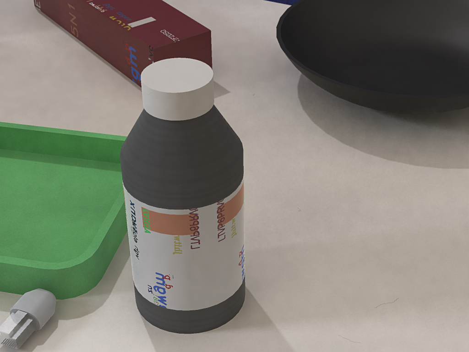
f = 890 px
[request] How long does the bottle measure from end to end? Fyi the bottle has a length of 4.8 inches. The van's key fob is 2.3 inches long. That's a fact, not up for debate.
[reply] 4.8 inches.
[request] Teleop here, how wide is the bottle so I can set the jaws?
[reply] 2 inches.
